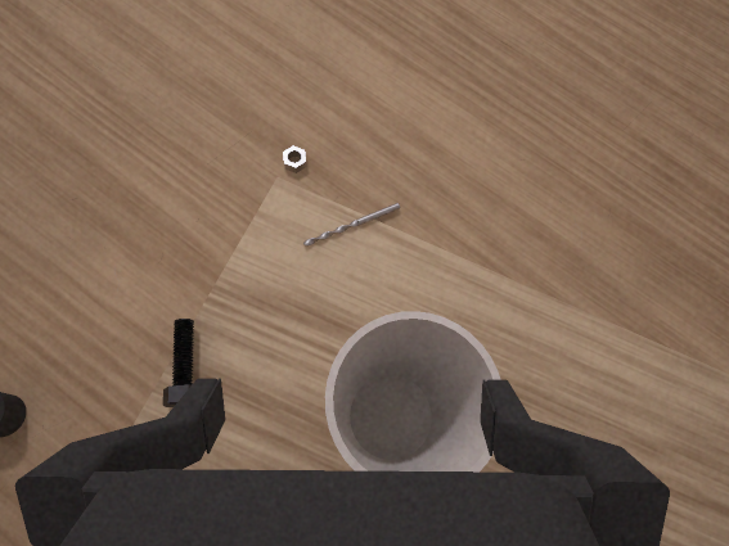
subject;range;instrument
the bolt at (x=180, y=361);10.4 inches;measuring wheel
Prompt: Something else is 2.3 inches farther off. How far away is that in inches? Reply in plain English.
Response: That would be 12.7 inches.

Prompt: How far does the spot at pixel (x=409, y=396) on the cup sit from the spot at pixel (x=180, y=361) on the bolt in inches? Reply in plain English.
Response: It comes to 4.5 inches.

